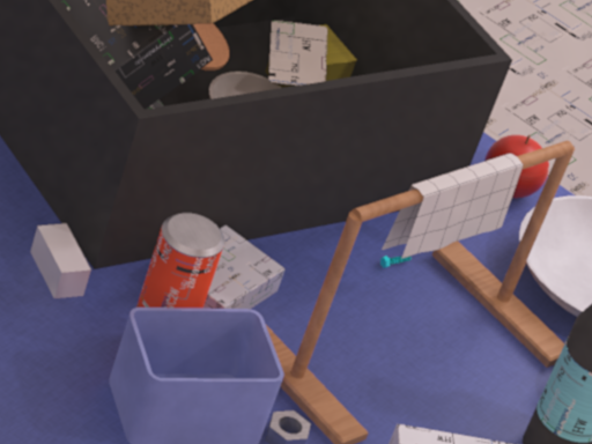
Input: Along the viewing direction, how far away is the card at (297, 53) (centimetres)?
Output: 250
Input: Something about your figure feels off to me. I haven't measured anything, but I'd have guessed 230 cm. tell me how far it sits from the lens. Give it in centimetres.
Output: 250
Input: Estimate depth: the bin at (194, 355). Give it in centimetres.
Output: 218
